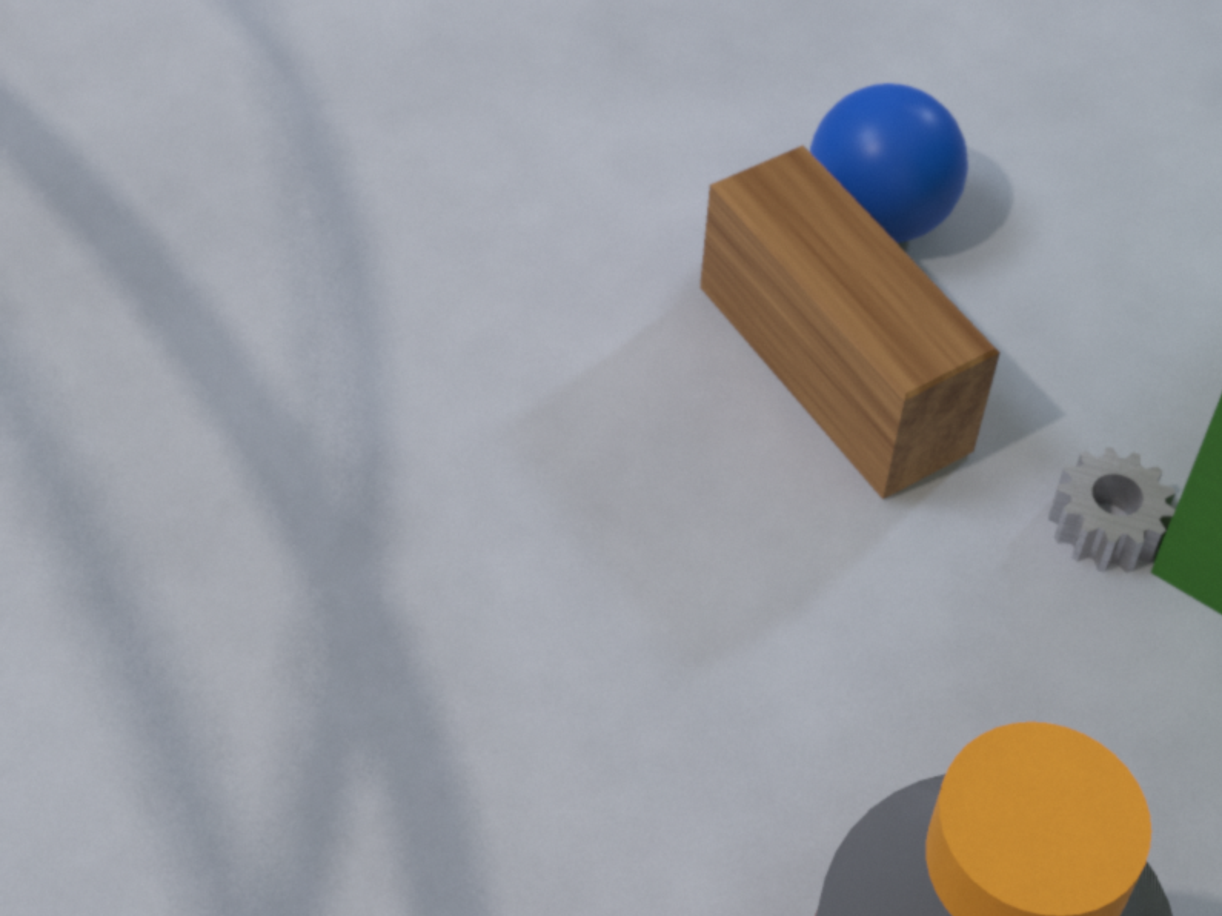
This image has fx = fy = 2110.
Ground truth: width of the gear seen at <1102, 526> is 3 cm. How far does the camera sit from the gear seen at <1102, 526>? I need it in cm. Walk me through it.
Real size ≈ 3.0 cm (from the question)
Edge pixels: (1055, 491), (1166, 528)
Apparent size = √((1166 - 1055)² + (528 - 491)²) = 117 px
Distance from the camera = focal length × real size / apparent size = 2110 × 3.0 / 117 = 54.1 cm
